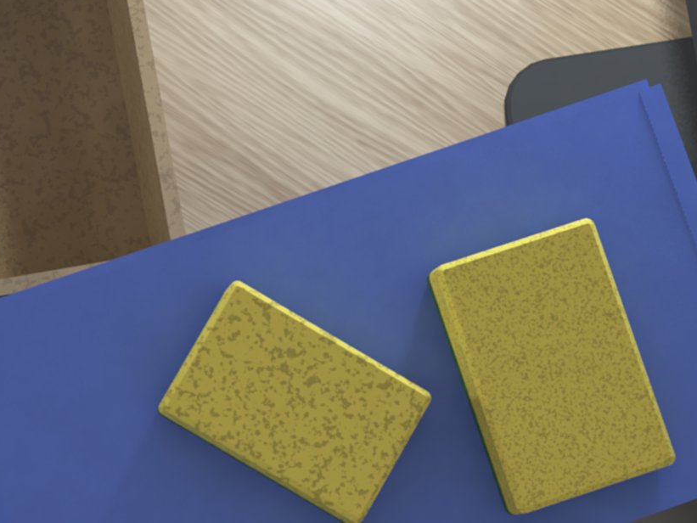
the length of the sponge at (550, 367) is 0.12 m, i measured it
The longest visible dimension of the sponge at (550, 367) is 0.12 m.
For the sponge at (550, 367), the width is 0.082 m.
